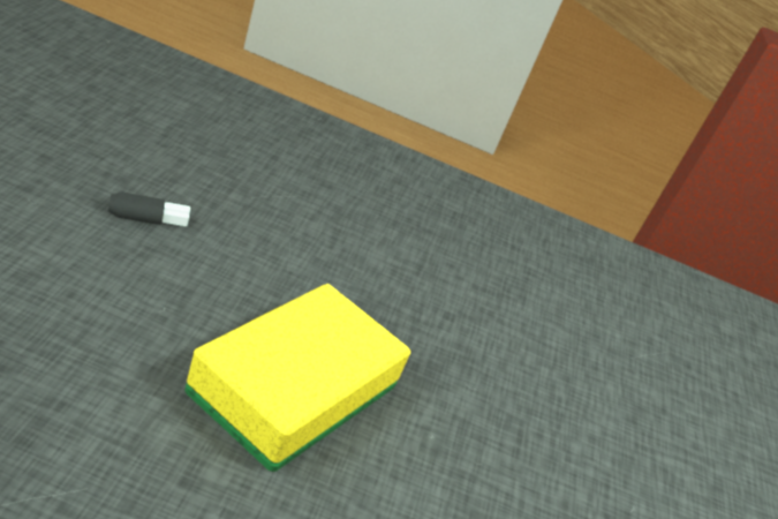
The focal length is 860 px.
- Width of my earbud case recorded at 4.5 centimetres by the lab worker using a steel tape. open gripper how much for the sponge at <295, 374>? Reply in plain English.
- The sponge at <295, 374> has a width of 6.8 centimetres.
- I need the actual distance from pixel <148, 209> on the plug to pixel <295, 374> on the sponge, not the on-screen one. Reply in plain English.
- Pixel <148, 209> on the plug and pixel <295, 374> on the sponge are 16.2 centimetres apart.
